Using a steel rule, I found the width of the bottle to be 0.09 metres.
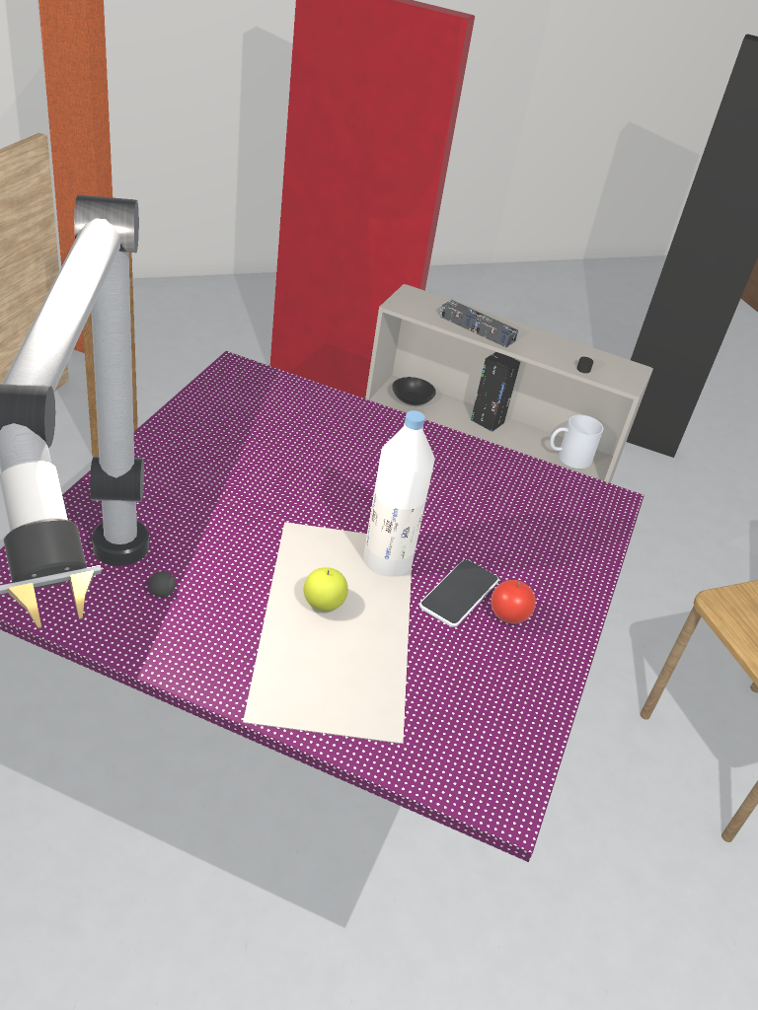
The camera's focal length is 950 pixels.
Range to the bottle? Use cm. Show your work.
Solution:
True span = 9.0 cm (from the question)
Edge pixels: (375, 489), (426, 497)
Apparent span = sqrt((426 - 375)^2 + (497 - 489)^2) = 52 px
Depth = focal length * true span / apparent span = 950 * 9.0 / 52 = 164.4 cm
